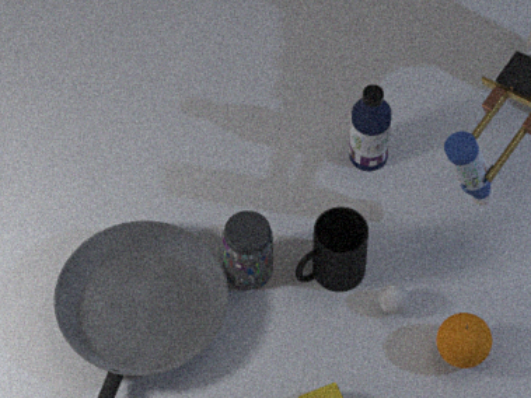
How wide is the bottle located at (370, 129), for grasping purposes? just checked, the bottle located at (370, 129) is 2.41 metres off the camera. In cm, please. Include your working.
Distance = 241.0 cm, as given
Edge pixels: (350, 126), (389, 129)
Size in the image = √((389 - 350)² + (129 - 126)²) = 39 px
Focal length ≈ 1800 px
Actual size = distance × size in the image / focal length = 241.0 × 39 / 1800 = 5.2 cm
